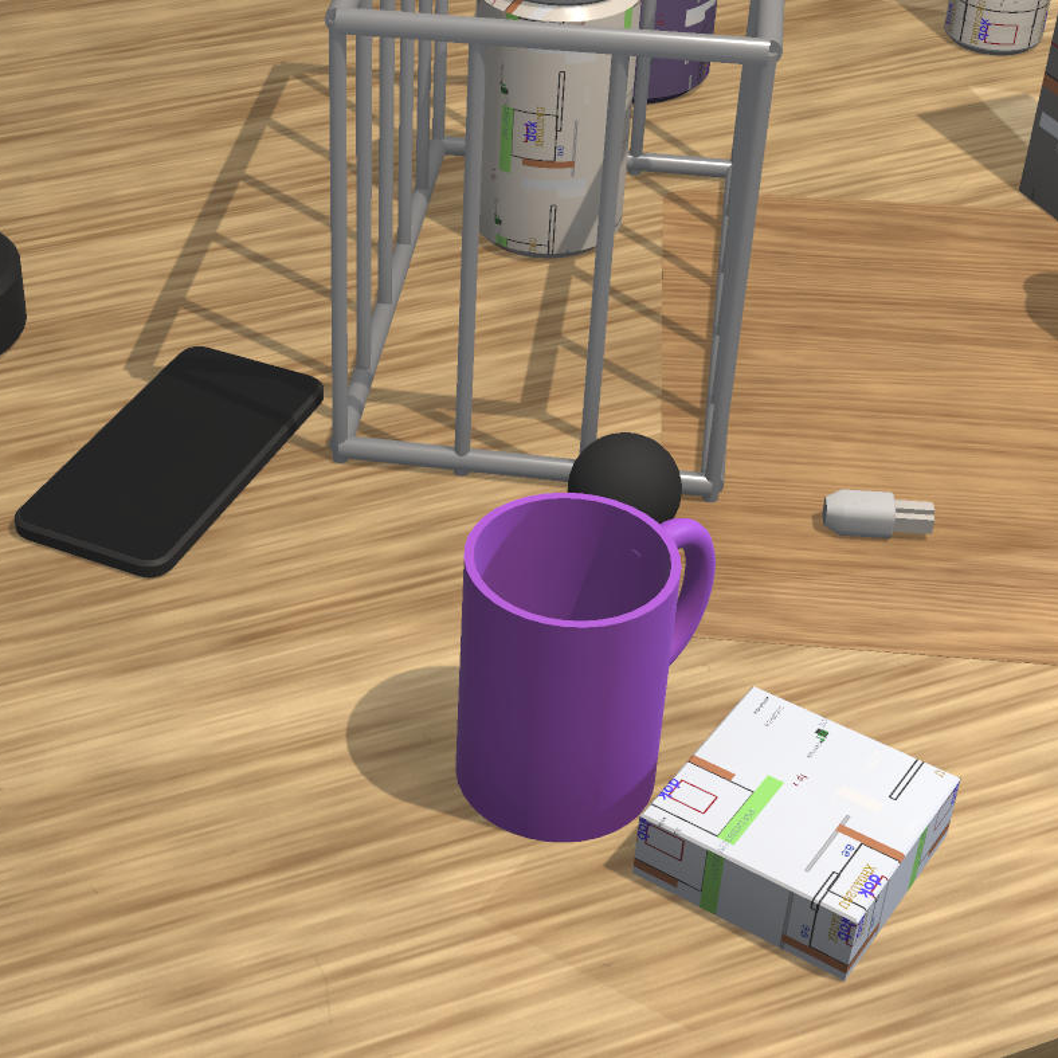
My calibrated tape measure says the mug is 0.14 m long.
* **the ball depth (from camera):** 0.951 m
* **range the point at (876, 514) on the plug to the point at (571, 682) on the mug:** 0.268 m
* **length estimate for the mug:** 0.14 m
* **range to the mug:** 0.78 m
